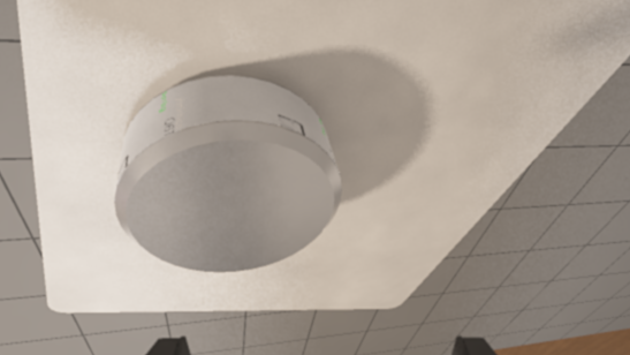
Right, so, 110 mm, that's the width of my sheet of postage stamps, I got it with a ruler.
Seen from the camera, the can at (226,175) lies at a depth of 150 mm.
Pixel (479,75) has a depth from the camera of 184 mm.
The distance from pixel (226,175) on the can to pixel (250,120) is 22 mm.
